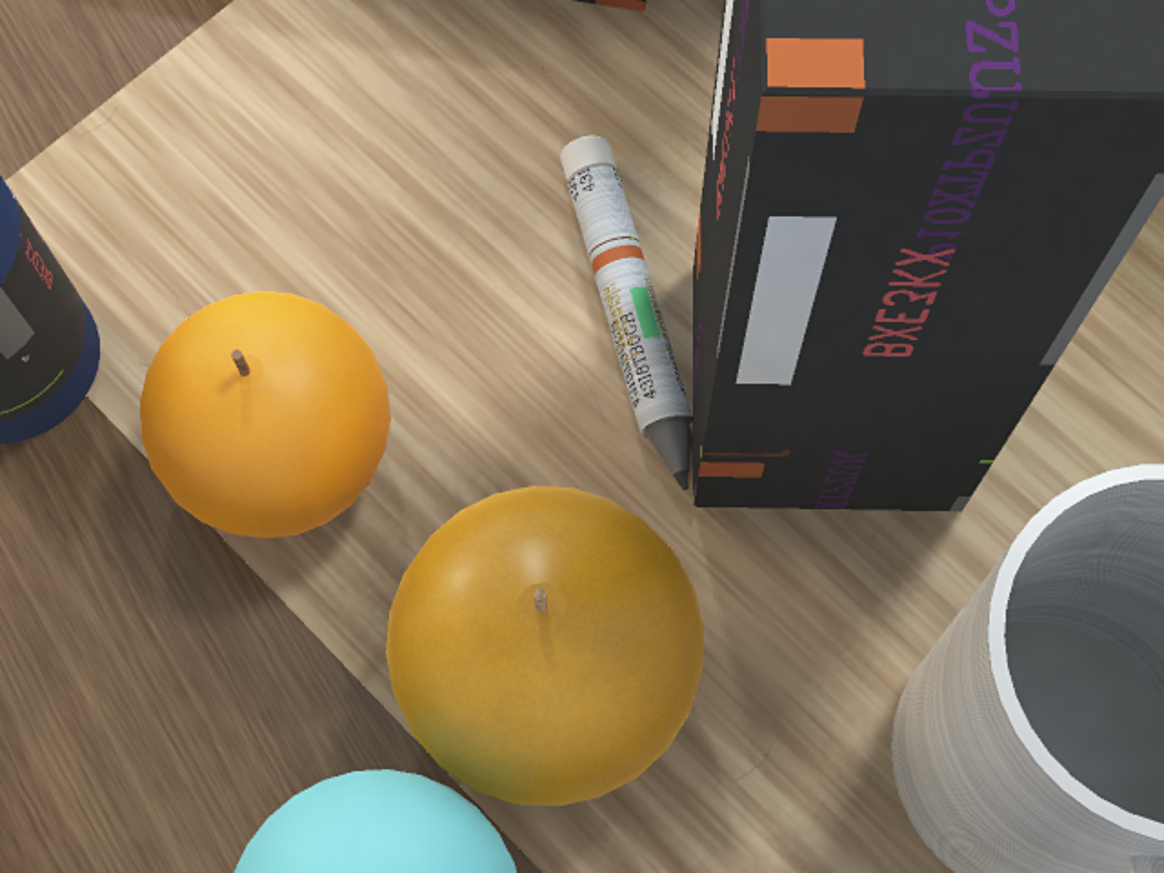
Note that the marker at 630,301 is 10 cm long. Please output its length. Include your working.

Actual size: about 10.0 cm (given)
No estimate is needed, so the answer is 10.0 cm.
